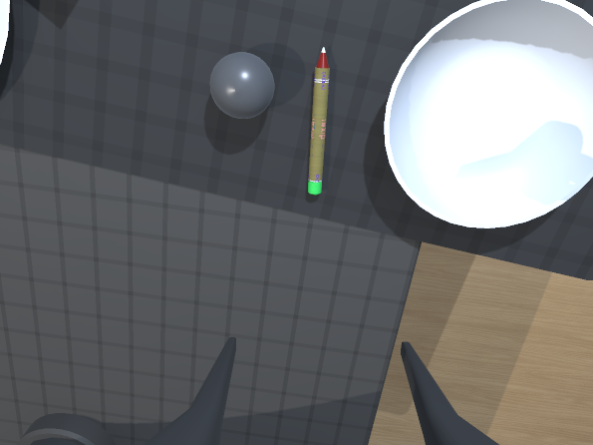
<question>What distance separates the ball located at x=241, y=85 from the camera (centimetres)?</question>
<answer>26.7</answer>
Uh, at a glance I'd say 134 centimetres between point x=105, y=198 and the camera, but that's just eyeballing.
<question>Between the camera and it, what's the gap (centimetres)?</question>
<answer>34.4</answer>
